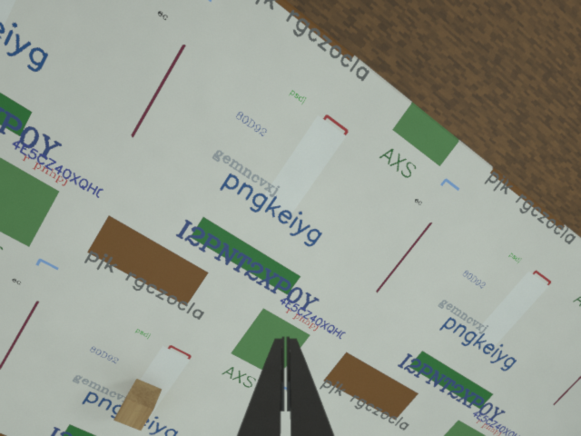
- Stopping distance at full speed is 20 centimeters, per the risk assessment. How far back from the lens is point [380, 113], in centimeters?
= 23.9
